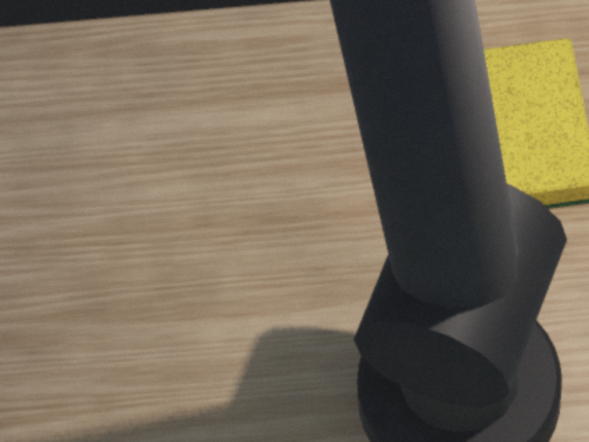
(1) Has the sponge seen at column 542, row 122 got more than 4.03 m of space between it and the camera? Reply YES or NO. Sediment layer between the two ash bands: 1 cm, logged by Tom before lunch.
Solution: NO
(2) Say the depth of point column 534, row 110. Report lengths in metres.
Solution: 2.75
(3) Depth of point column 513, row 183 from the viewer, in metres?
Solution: 2.73
